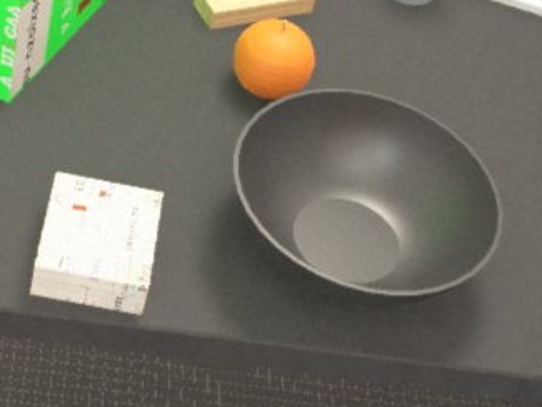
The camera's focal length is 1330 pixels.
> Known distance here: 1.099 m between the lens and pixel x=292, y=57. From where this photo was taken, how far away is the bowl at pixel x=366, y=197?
1.08 m
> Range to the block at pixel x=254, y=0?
1.196 m
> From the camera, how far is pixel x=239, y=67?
1.113 m
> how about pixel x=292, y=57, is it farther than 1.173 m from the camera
nope
